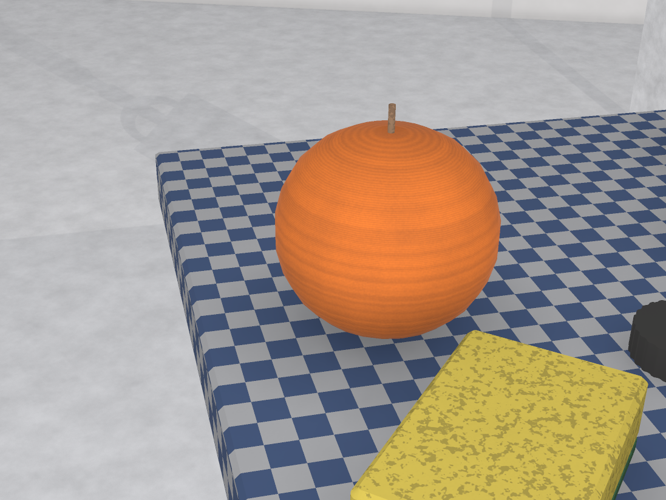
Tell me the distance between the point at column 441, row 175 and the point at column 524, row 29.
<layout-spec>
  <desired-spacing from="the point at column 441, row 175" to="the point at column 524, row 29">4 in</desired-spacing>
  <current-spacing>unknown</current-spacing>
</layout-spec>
122 in

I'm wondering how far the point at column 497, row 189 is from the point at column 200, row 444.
41 in

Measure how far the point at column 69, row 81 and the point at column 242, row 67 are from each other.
19 in

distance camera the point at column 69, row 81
110 in

